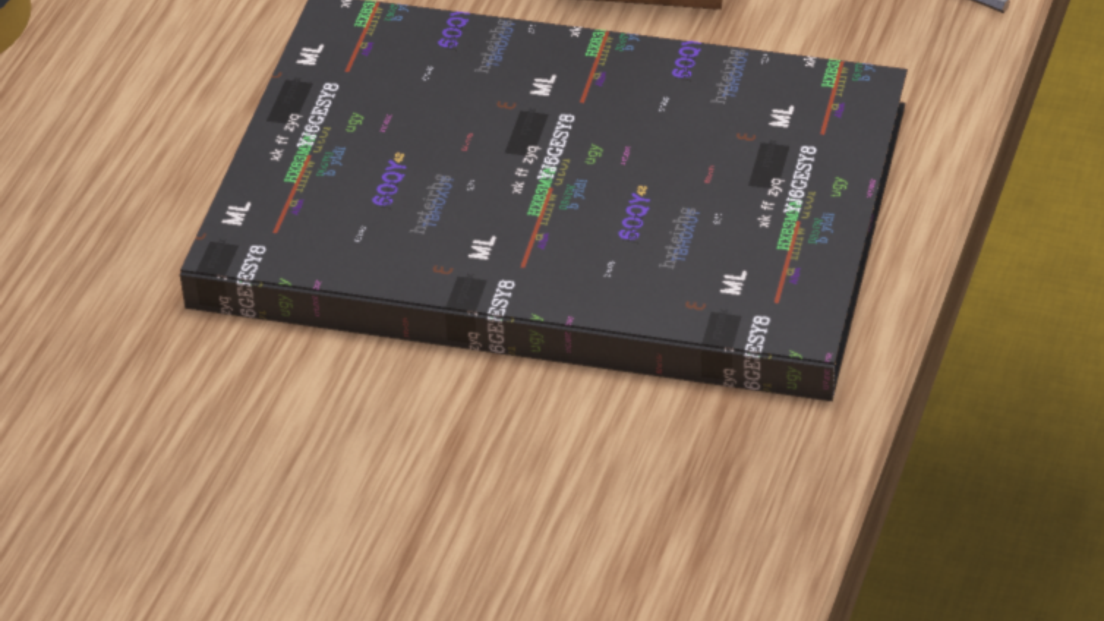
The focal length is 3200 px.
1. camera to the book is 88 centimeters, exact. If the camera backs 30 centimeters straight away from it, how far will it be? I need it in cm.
118 centimeters.
